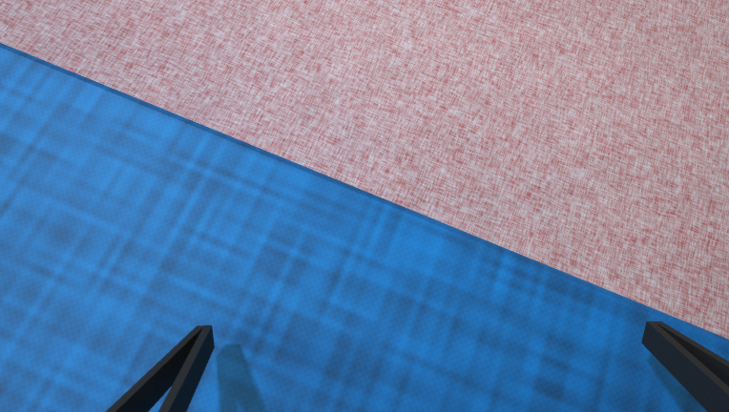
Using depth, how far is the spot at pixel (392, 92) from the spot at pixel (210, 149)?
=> approx. 77.6 centimeters
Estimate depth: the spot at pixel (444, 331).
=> approx. 11.1 centimeters
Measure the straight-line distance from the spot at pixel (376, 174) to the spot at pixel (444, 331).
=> approx. 70.8 centimeters
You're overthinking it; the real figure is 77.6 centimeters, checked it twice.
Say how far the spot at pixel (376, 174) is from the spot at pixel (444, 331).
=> 77.6 centimeters
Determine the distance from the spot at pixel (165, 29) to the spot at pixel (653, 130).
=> approx. 106.4 centimeters
